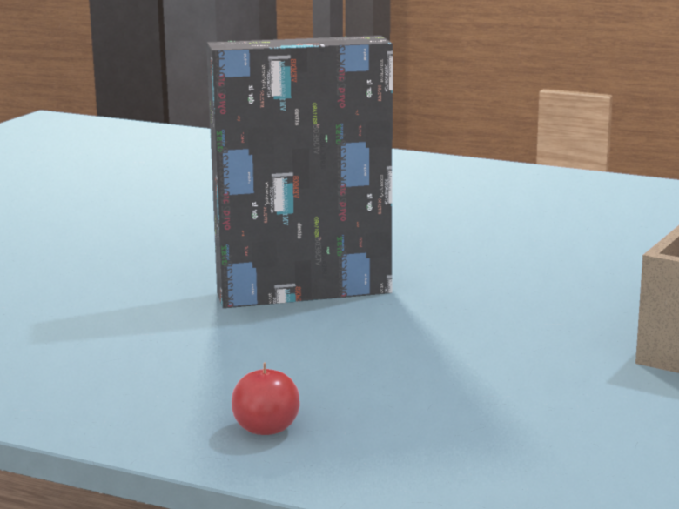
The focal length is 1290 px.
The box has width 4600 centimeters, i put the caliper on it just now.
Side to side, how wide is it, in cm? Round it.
4600 centimeters can't be right. It looks like about 20 centimeters.

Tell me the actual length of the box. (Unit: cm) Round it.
around 30 centimeters

